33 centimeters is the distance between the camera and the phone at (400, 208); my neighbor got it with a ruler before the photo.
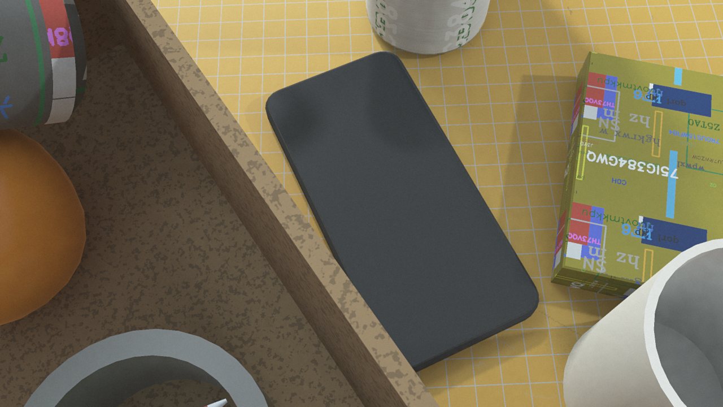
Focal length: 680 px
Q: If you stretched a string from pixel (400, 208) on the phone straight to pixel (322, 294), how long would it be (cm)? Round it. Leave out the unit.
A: 13
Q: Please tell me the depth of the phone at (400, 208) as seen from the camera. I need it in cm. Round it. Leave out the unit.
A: 33
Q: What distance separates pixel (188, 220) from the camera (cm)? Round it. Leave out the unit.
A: 33
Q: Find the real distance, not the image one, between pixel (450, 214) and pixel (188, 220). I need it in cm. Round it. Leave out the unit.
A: 13
